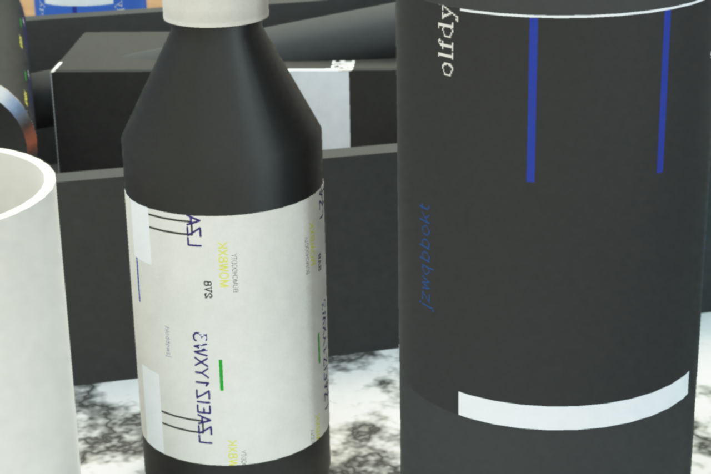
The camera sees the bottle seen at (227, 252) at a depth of 18 inches.
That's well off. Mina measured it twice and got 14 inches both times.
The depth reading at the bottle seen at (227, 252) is 14 inches.
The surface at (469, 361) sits 14 inches from the camera.
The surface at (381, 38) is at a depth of 21 inches.
